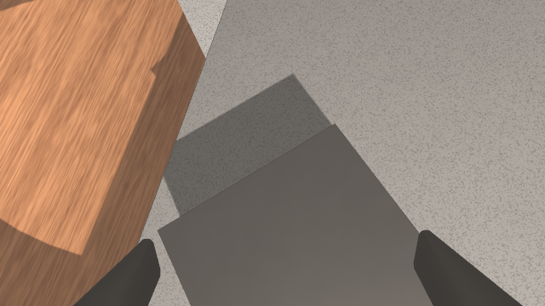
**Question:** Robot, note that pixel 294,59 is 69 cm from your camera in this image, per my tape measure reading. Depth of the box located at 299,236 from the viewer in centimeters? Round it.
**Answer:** 43

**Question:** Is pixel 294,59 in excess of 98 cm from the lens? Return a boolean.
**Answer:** False

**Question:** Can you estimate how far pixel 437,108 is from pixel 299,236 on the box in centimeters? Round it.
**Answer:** 37

